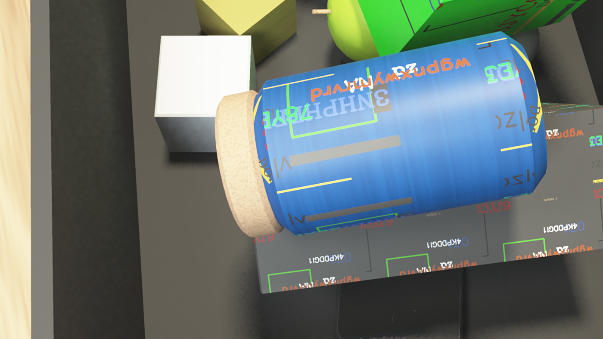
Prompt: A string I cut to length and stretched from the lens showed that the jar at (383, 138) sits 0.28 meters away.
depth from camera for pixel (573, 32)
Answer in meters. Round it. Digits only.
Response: 0.5

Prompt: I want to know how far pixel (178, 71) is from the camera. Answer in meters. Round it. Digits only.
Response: 0.44

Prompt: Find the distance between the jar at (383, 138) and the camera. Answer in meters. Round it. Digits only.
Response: 0.28

